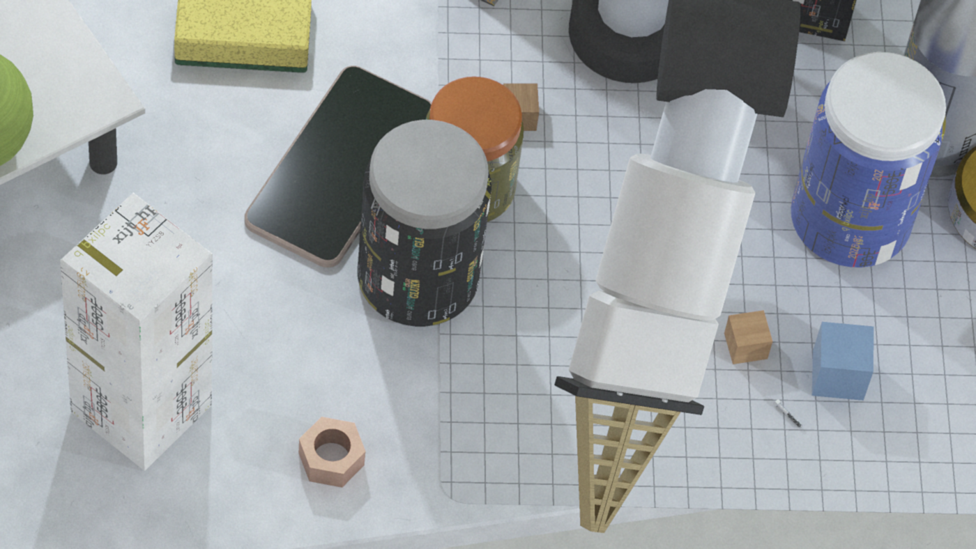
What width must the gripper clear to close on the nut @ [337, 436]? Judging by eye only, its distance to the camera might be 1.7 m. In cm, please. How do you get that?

Distance ≈ 227.6 cm
Edges: (299, 446), (365, 458)
Size in the image = √((365 - 299)² + (458 - 446)²) = 67 px
Focal length ≈ 3480 px
True size = distance × size in the image / focal length = 227.6 × 67 / 3480 = 4.4 cm
